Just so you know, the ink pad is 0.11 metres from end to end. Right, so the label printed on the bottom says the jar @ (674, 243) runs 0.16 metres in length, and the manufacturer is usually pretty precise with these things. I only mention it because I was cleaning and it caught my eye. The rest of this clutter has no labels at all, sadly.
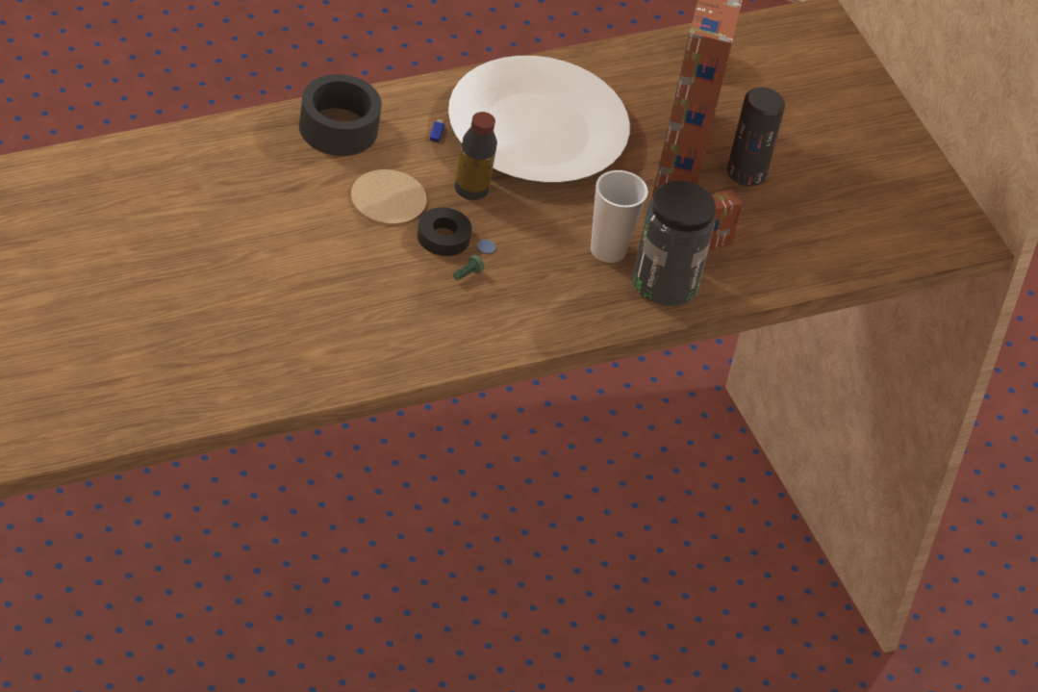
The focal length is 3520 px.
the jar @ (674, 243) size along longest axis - 0.16 metres.
